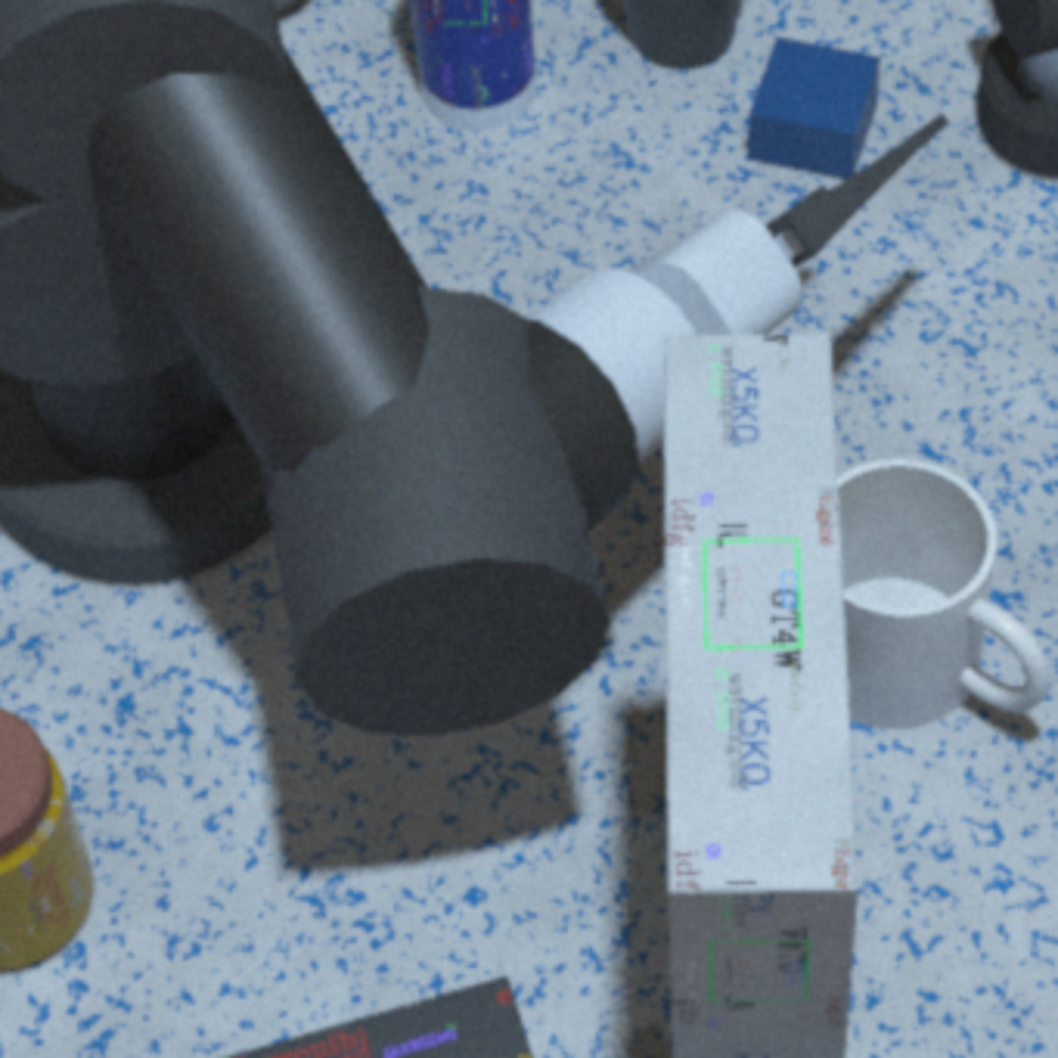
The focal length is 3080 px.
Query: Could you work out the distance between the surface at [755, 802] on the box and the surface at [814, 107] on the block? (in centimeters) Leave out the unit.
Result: 57
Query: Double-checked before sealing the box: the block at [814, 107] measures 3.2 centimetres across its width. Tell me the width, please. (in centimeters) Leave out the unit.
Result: 3.2
